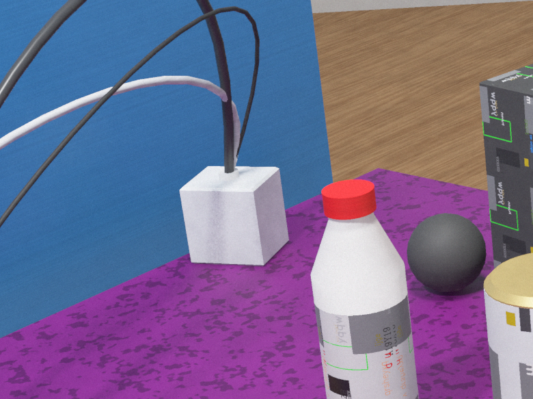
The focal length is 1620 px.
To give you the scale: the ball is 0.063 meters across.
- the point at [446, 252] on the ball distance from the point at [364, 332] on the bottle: 0.267 meters.
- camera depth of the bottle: 1.051 meters.
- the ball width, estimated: 0.063 meters.
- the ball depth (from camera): 1.295 meters.
